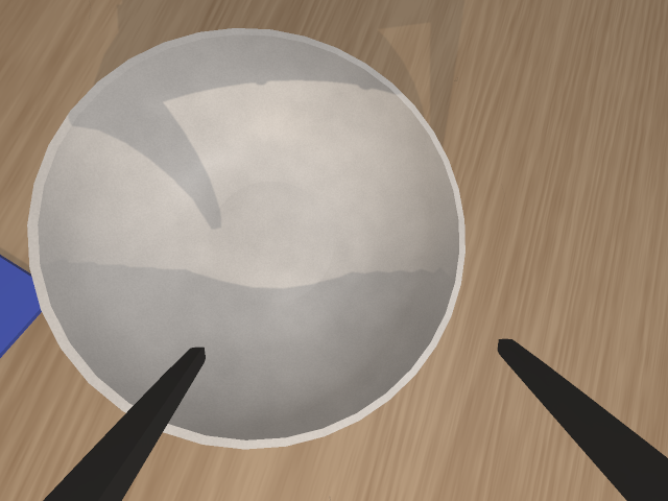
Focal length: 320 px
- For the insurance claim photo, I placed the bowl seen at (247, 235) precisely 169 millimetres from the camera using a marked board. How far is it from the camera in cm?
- 16.9 cm
